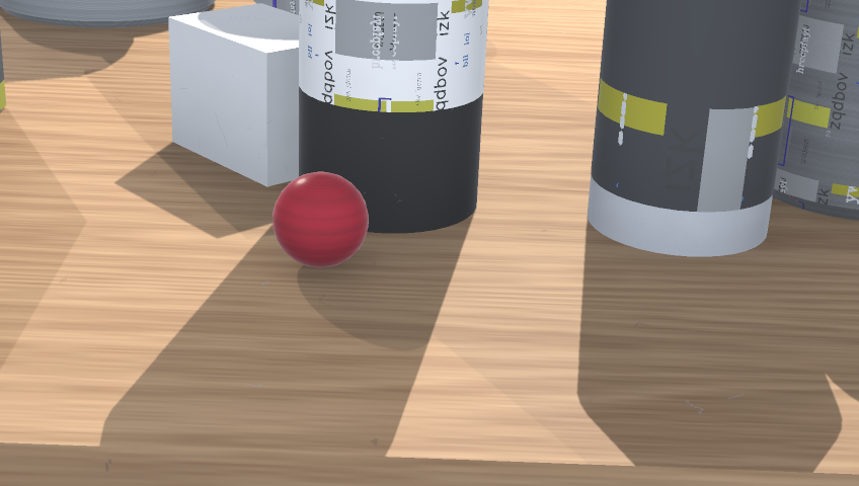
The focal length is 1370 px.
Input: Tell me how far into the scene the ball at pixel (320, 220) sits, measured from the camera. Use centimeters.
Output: 39 centimeters
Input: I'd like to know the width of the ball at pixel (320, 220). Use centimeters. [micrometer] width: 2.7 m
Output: Roughly 2.7 centimeters. The 2.7 m figure must have the wrong number or unit.
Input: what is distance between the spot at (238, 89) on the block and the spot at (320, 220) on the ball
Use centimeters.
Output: 9.6 centimeters
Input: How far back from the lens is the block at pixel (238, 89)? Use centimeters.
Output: 46.7 centimeters
